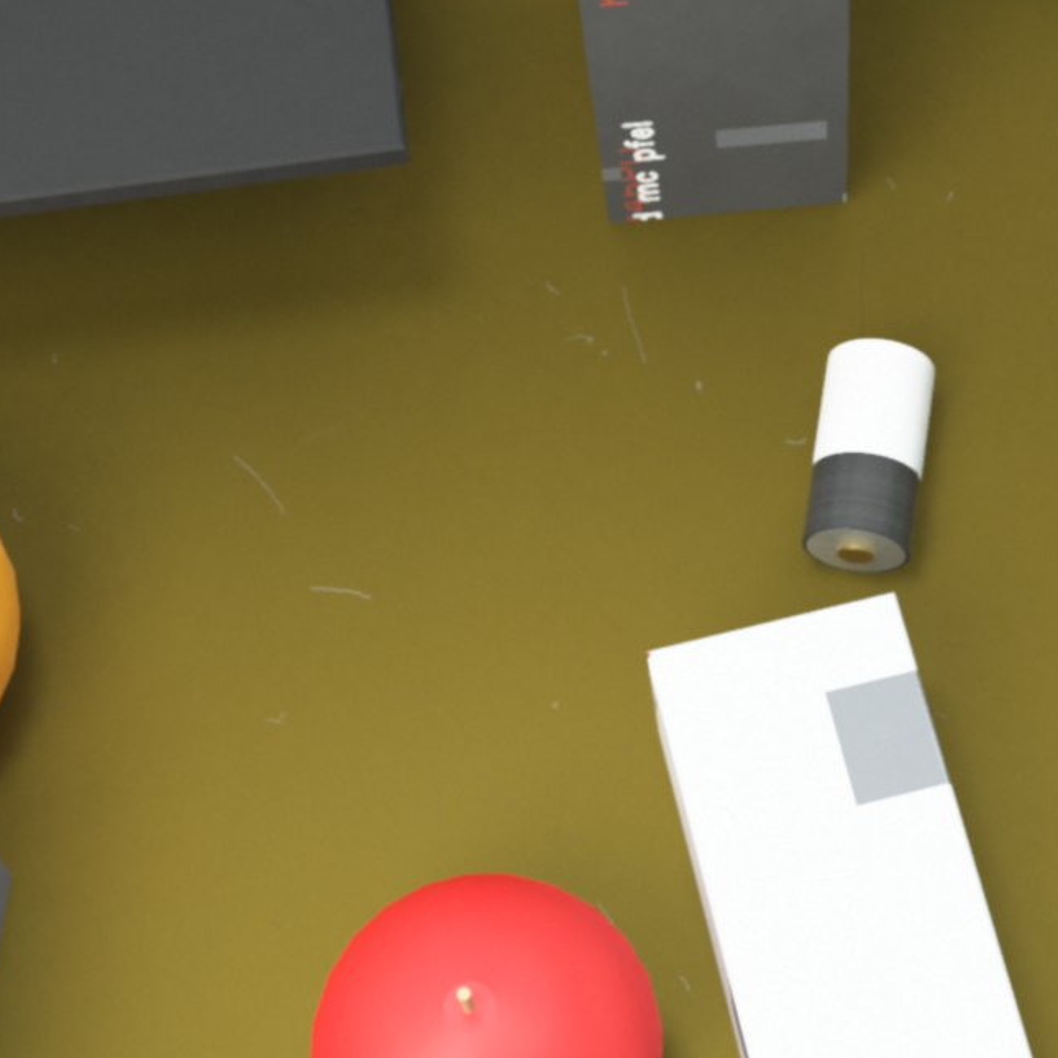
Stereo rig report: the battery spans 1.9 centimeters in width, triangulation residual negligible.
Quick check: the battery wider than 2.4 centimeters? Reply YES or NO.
NO
